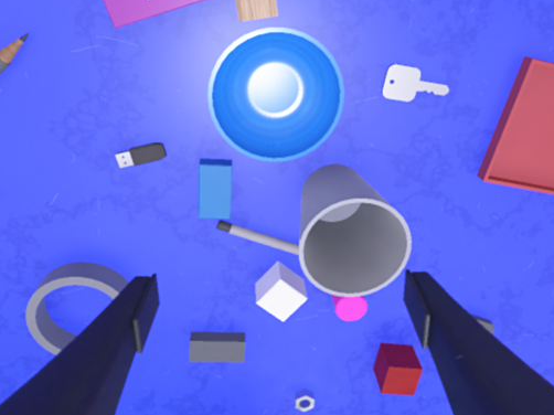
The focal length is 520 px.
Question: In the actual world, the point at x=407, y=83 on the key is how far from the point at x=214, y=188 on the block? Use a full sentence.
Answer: A straight line from the point at x=407, y=83 on the key to the point at x=214, y=188 on the block would be 178 mm long.

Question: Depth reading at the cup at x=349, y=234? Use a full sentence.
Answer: Along the camera's viewing axis, the cup at x=349, y=234 is 443 mm out.

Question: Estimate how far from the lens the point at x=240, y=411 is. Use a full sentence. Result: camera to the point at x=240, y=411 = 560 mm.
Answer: The range from the camera to the point at x=240, y=411 is 560 mm.

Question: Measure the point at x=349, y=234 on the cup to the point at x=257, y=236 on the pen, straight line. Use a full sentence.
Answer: The point at x=349, y=234 on the cup and the point at x=257, y=236 on the pen are 80 mm apart.

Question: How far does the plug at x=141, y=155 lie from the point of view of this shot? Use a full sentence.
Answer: In camera coordinates, the plug at x=141, y=155 has a depth of 418 mm.

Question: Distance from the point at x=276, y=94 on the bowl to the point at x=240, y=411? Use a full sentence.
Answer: The point at x=276, y=94 on the bowl and the point at x=240, y=411 are 342 mm apart.

